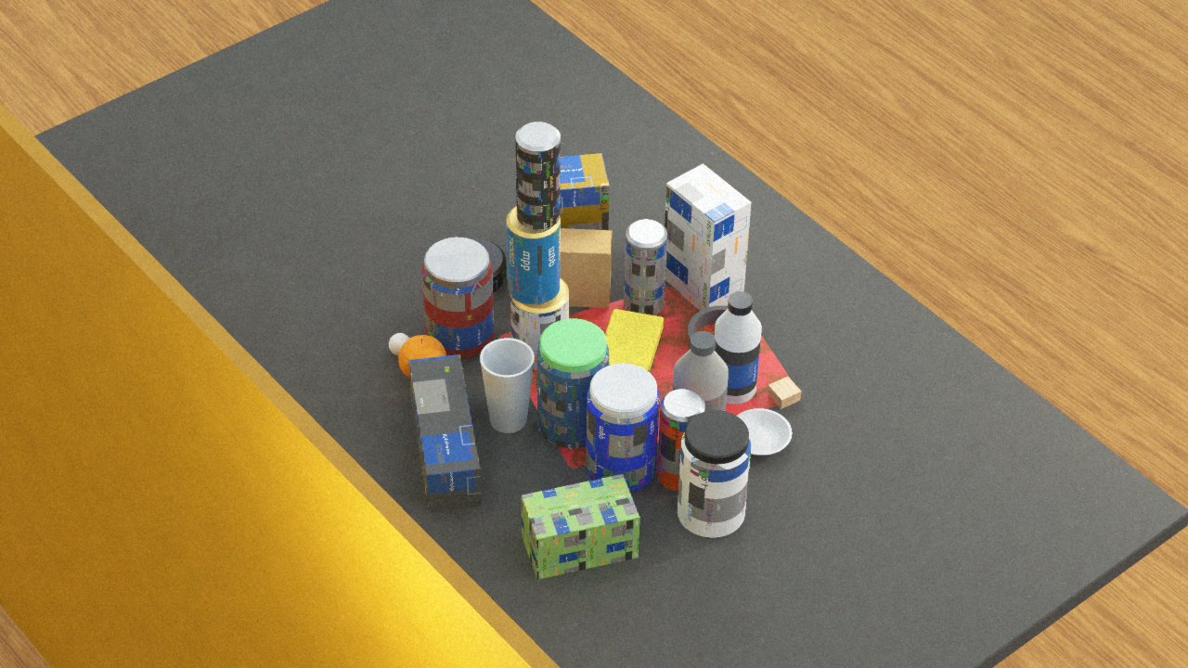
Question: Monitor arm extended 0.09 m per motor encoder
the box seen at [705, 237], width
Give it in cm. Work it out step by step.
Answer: Depth ~ 303.0 cm
Edges: (667, 235), (747, 239)
Span in the image = sqrt((747 - 667)**2 + (239 - 235)**2) = 80 px
Focal length ~ 2340 px
True span = depth * span in the image / focal length = 303.0 * 80 / 2340 = 10.4 cm
